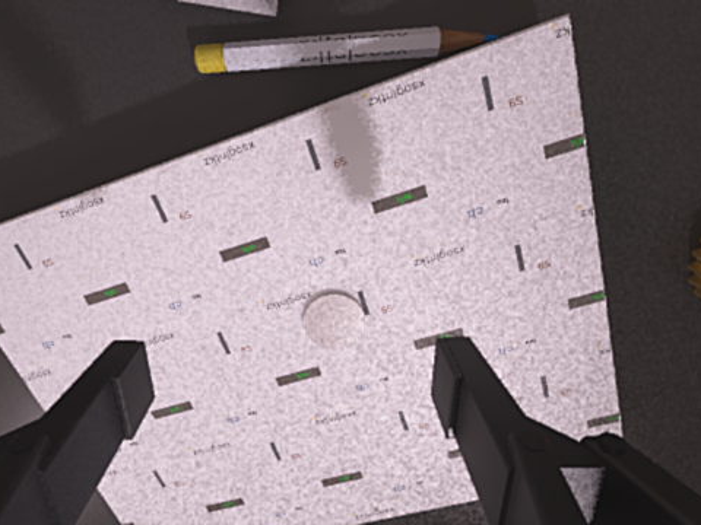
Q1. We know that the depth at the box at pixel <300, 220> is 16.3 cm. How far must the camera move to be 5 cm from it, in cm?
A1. 11.3 cm.

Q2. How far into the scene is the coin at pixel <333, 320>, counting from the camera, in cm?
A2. About 17.6 cm.

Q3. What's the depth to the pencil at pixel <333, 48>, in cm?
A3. About 15.5 cm.

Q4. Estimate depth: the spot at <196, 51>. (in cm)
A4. About 15.3 cm.

